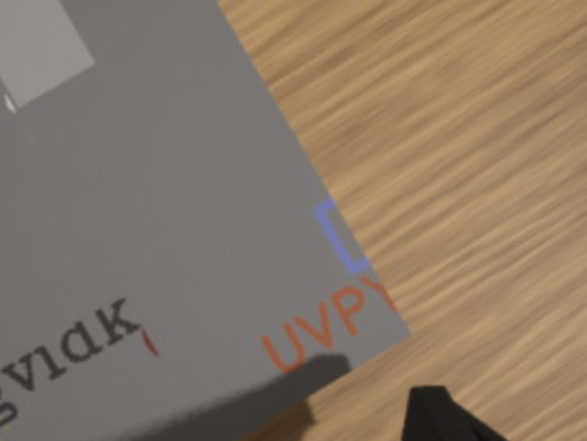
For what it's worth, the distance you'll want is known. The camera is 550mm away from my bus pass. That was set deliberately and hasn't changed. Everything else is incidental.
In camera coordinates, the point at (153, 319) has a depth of 116mm.
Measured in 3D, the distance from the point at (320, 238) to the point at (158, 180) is 31mm.
